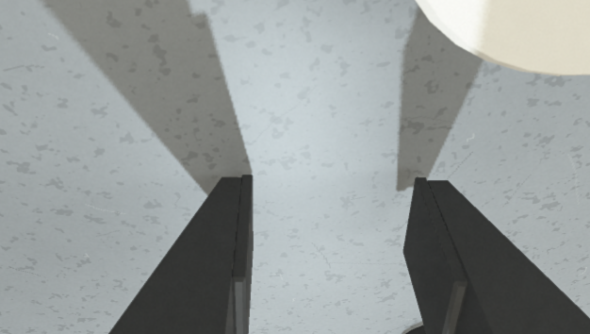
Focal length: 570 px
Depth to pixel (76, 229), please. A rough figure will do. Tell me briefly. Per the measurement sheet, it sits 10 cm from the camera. Depth: 10 cm.
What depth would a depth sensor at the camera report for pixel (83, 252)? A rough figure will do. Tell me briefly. 11 cm from the camera.
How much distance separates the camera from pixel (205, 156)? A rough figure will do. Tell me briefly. 9 cm from the camera.
